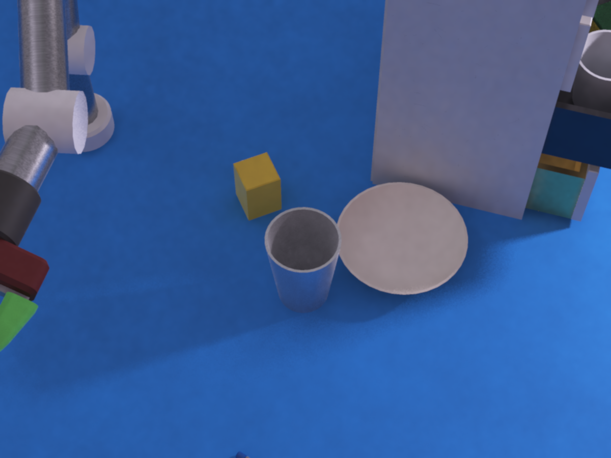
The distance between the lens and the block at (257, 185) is 1.33 m.
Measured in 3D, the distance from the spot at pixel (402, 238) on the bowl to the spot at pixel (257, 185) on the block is 0.19 m.
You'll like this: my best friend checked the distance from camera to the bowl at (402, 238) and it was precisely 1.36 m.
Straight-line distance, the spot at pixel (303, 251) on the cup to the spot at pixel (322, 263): 0.03 m.
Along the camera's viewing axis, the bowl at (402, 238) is 1.36 m out.
